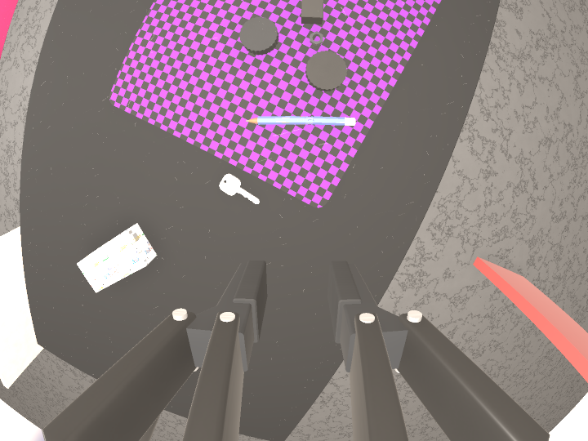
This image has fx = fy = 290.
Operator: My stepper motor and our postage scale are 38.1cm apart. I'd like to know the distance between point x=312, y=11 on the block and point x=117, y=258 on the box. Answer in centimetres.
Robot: 42.8cm
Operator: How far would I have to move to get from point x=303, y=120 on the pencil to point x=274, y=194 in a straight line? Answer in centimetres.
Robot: 10.5cm
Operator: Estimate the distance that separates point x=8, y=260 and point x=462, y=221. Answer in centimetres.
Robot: 200.1cm
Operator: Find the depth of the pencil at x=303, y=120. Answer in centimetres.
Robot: 35cm
